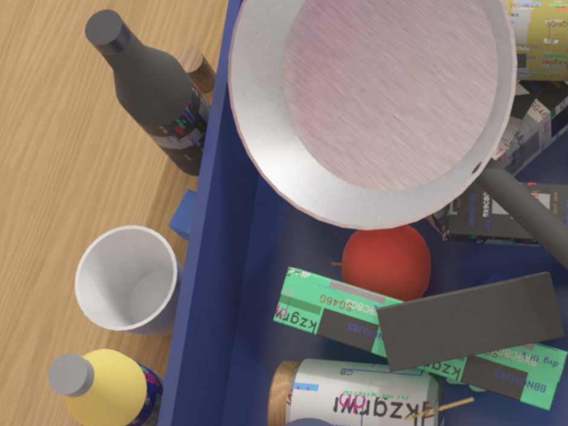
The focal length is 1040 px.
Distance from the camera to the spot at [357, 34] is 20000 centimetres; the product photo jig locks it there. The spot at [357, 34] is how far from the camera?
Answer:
20000 centimetres can't be right. It looks like about 83.4 centimetres.
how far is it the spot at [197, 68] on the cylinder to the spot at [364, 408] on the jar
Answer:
Around 36.5 centimetres
